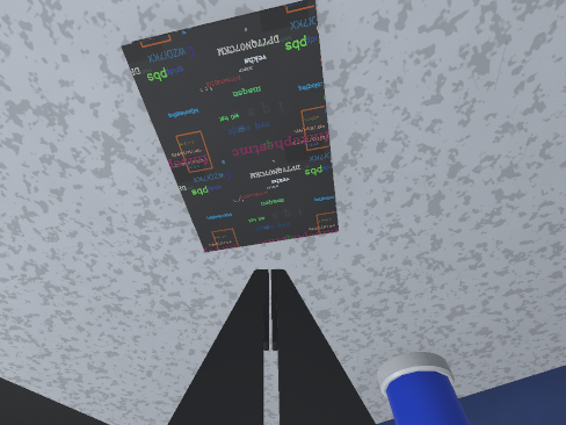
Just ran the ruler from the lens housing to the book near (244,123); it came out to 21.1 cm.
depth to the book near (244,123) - 21.1 cm
